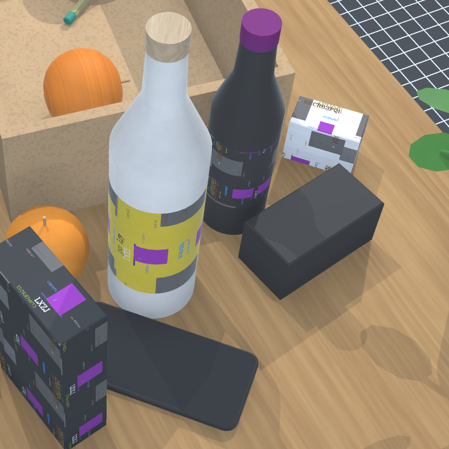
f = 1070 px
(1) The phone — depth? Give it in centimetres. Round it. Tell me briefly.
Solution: About 88 cm from the camera.
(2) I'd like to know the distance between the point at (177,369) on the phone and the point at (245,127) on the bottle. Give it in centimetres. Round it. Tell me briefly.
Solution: Around 20 cm.
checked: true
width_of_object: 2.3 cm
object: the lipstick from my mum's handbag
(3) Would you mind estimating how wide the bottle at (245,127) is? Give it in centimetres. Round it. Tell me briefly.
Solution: I'd put it at 6 cm.
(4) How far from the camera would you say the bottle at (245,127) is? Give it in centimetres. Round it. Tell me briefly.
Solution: Roughly 85 cm from the viewpoint.
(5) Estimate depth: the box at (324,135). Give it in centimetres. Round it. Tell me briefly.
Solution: Its depth is about 97 cm.
